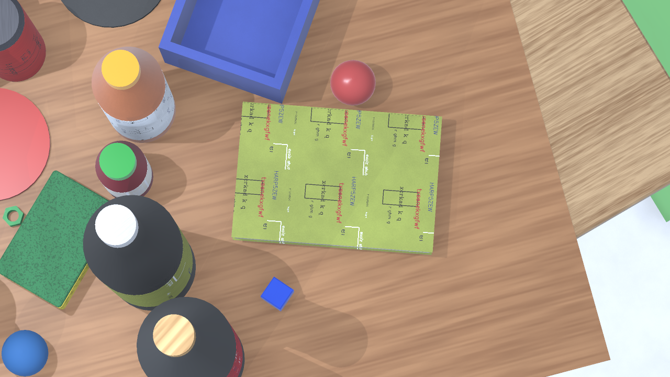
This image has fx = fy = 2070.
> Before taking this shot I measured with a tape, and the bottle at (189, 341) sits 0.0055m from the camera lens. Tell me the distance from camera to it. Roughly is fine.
That 0.0055m doesn't fit this picture. I'd estimate 1.5m.
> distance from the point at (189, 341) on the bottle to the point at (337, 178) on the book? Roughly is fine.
about 0.3m
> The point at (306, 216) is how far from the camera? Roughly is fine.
about 1.8m
